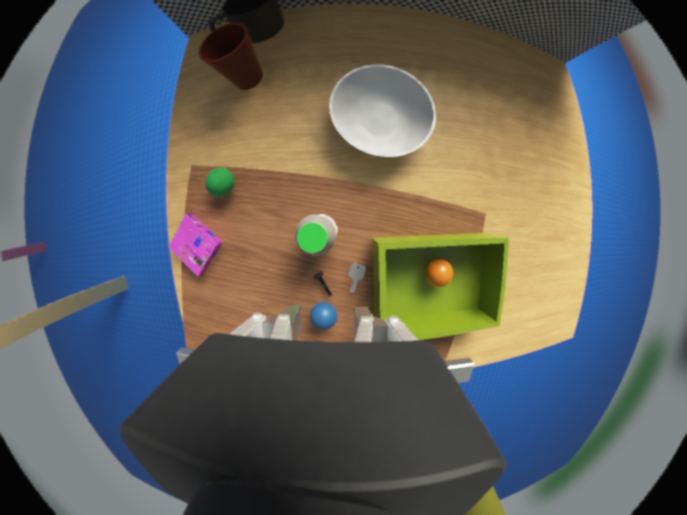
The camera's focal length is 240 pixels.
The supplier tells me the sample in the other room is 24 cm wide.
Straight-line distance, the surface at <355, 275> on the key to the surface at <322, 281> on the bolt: 4.8 cm.
